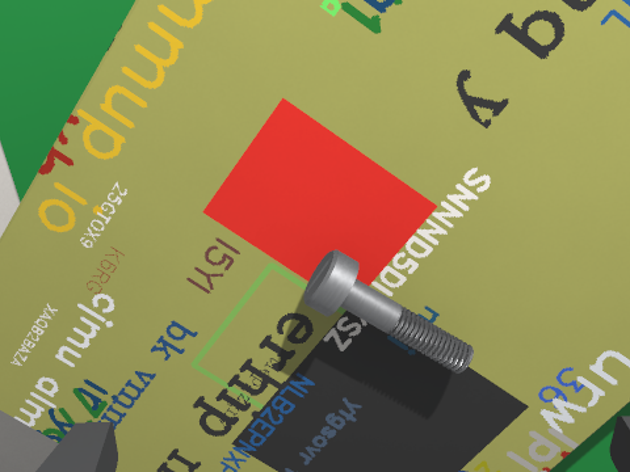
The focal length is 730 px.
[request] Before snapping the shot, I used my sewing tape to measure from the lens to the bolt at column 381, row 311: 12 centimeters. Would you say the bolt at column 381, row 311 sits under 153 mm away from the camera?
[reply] Yes.
